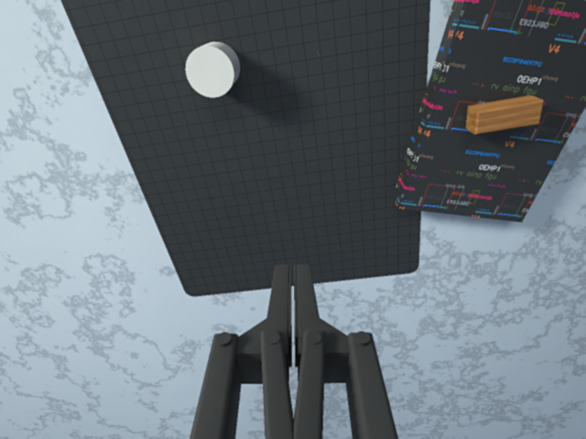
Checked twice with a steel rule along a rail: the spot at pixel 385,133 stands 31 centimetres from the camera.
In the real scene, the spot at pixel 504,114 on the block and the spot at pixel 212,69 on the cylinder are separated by 22 centimetres, point to point.
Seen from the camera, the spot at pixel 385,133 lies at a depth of 31 centimetres.
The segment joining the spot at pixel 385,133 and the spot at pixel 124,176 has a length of 25 centimetres.
